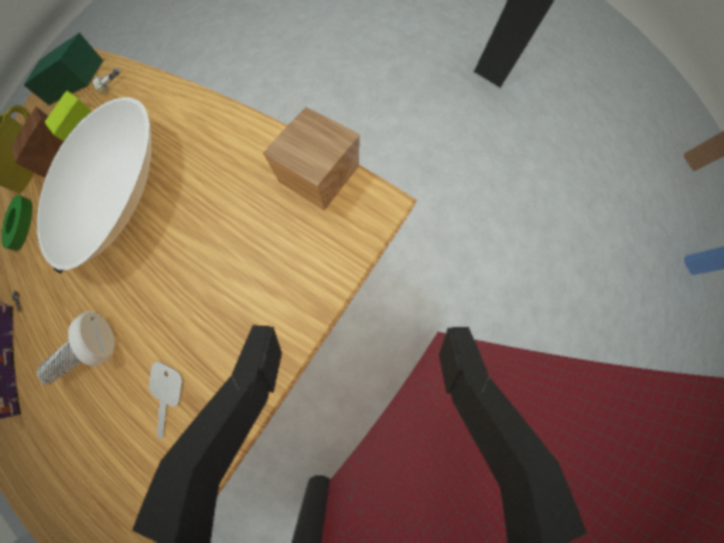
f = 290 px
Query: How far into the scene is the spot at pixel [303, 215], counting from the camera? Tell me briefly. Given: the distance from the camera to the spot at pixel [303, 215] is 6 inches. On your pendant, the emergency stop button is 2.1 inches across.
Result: Along the camera's viewing axis, the spot at pixel [303, 215] is 6 inches out.
